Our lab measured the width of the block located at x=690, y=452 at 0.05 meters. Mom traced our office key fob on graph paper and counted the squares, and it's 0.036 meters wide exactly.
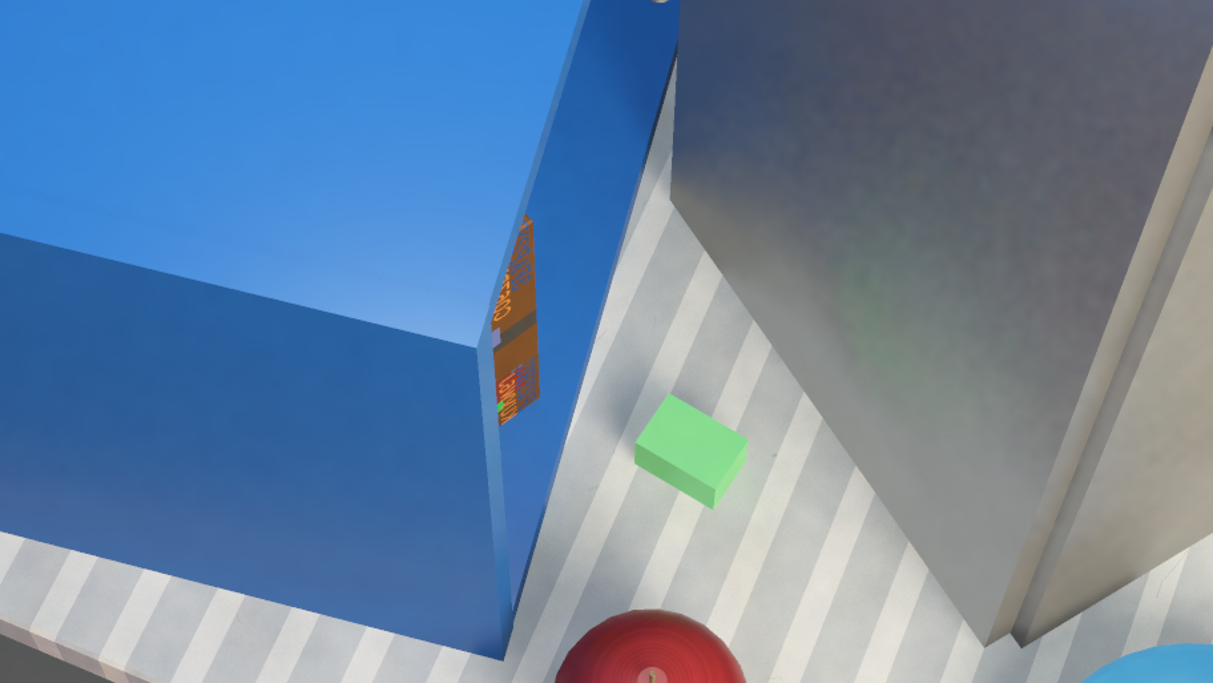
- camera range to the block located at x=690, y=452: 1.37 meters
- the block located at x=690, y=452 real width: 0.05 meters
